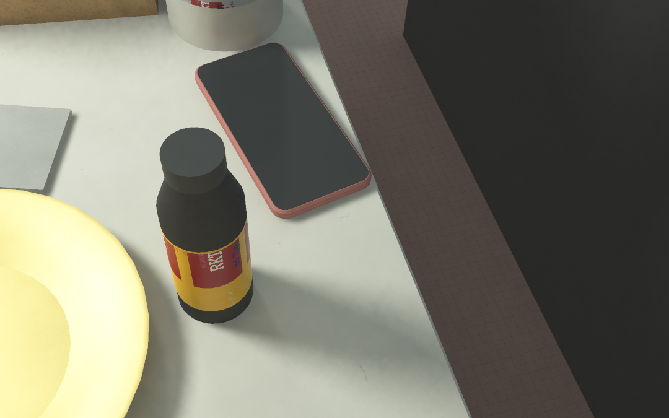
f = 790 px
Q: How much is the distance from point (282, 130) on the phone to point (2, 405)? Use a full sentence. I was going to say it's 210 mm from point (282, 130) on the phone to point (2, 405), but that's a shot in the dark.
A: The segment joining point (282, 130) on the phone and point (2, 405) has a length of 240 mm.
